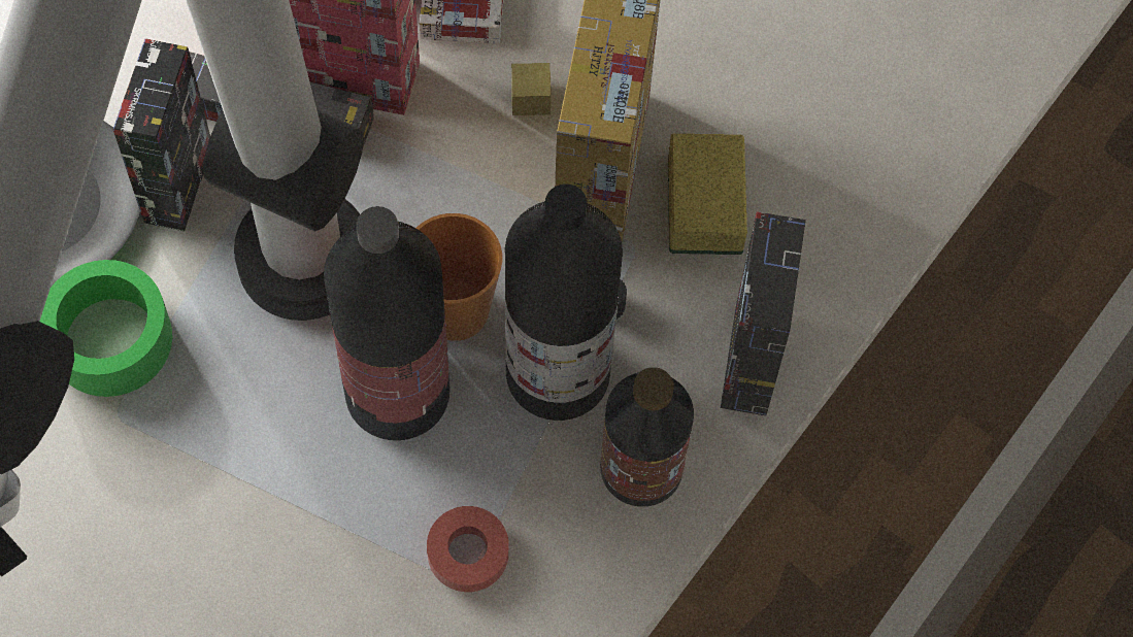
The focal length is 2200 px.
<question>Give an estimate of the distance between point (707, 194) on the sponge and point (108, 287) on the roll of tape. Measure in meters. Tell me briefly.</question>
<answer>roughly 0.52 metres</answer>
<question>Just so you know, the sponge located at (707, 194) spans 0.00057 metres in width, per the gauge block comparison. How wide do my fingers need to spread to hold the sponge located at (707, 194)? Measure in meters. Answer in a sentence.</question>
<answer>0.00057 metres can't be right. It looks like about 0.07 metres.</answer>
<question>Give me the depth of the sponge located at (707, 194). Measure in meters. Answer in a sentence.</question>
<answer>That's 1.88 metres.</answer>
